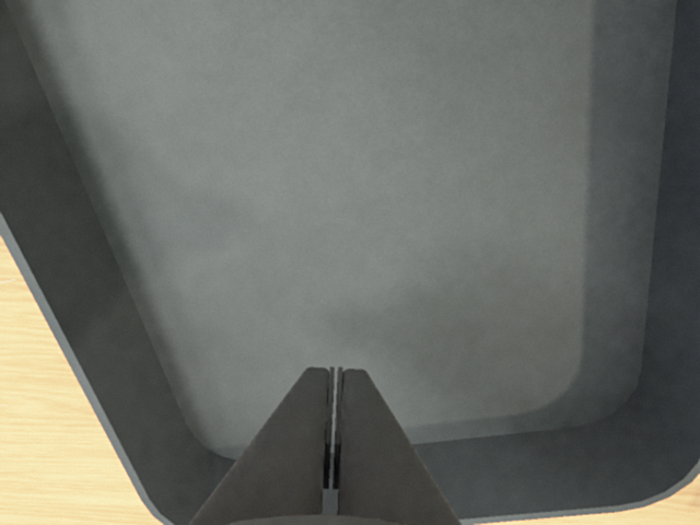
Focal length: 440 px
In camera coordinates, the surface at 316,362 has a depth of 19.1 cm.
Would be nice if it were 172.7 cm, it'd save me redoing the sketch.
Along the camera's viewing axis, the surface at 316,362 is 19.1 cm out.
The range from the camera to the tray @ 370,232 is 16.6 cm.
